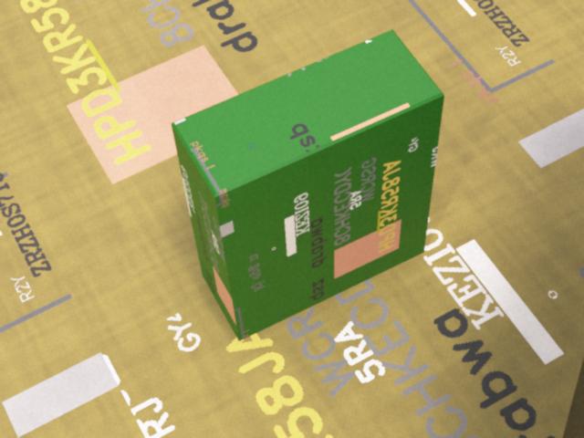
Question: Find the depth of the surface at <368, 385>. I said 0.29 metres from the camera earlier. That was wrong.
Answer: Approximately 0.36 metres.

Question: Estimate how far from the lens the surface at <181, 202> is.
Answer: Approximately 0.41 metres.

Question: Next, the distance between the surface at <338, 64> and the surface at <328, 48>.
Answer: Approximately 0.13 metres.

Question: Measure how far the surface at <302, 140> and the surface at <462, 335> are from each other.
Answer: Approximately 0.11 metres.

